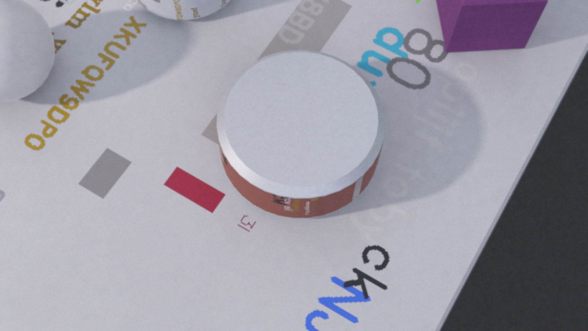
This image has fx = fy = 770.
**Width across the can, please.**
Approx. 8.3 cm

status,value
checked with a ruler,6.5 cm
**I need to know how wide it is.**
6.5 cm

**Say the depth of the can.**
Approx. 30.1 cm

